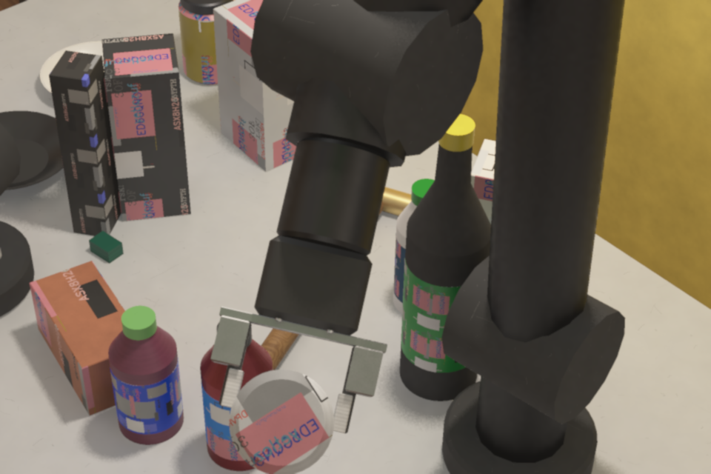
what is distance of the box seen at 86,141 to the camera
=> approx. 142.9 centimeters
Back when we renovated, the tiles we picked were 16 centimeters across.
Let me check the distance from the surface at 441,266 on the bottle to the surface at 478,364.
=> approx. 10 centimeters
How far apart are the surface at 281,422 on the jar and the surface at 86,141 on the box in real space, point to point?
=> approx. 66.1 centimeters
